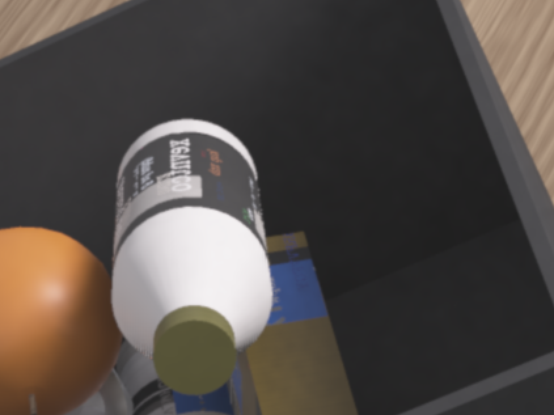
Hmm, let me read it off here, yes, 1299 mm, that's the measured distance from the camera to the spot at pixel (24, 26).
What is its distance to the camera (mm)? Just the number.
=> 1299
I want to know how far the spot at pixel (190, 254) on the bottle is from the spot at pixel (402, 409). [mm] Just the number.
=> 249
